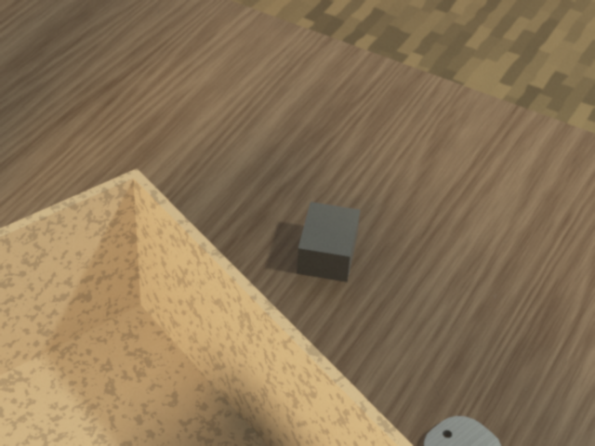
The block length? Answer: I'd put the block at 3.4 centimeters.
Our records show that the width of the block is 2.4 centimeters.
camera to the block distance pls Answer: Depth: 54.7 centimeters.
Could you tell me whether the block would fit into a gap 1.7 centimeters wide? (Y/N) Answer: N
